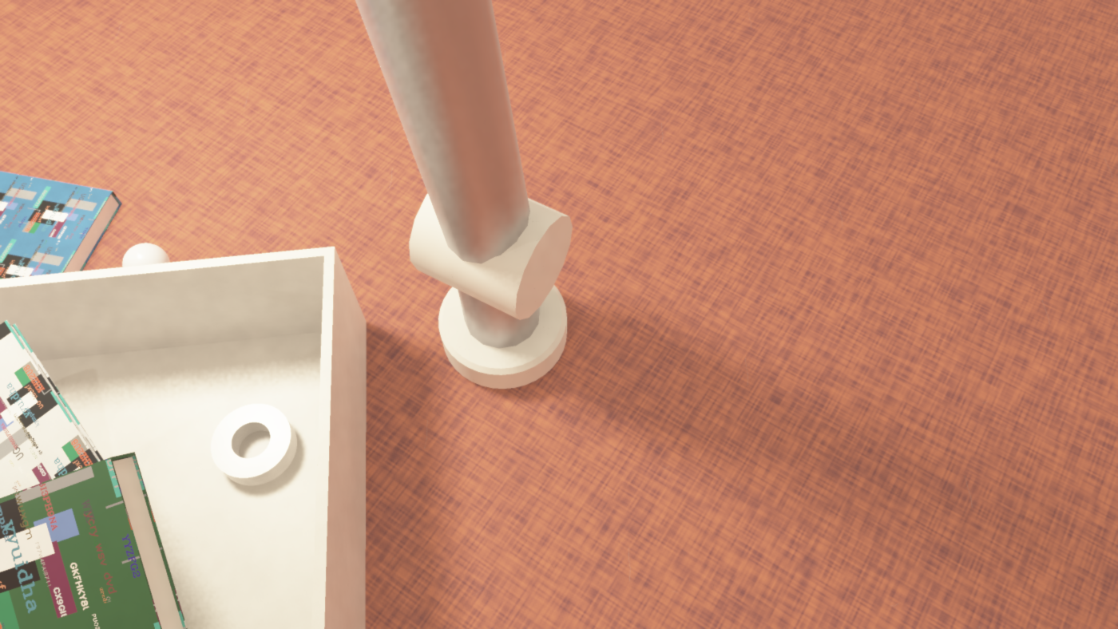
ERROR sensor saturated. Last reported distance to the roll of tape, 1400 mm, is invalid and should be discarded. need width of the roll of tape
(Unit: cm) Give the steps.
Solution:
Depth: about 69.5 cm
Edge pixels: (224, 473), (283, 415)
Apparent size = sqrt((283 - 224)^2 + (473 - 415)^2) = 83 px
Focal length: about 850 px
Actual size = depth * apparent size / focal length = 69.5 * 83 / 850 = 6.8 cm
